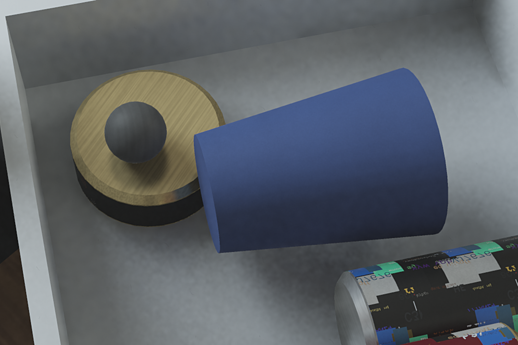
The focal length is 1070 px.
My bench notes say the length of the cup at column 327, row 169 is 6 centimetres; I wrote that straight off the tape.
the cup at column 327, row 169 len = 6 centimetres
